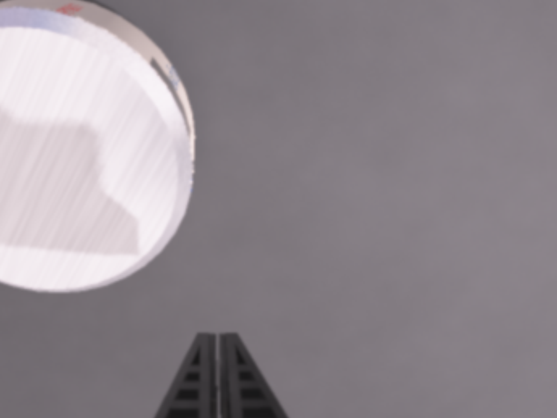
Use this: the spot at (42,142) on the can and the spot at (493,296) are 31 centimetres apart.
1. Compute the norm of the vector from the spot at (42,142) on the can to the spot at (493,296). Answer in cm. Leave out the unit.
31
